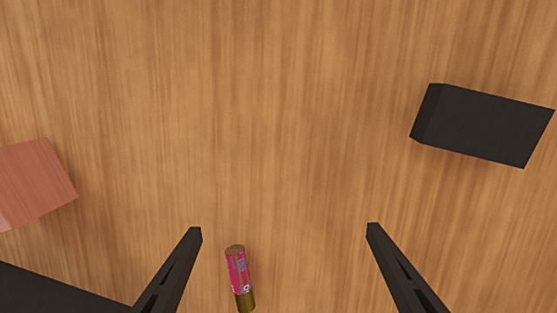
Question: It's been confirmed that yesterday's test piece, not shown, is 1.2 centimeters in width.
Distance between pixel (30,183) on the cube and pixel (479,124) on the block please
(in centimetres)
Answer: 26.9

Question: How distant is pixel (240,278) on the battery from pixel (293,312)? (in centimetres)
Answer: 5.6

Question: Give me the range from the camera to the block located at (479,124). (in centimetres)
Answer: 14.1

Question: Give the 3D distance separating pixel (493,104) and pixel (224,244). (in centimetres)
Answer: 18.7

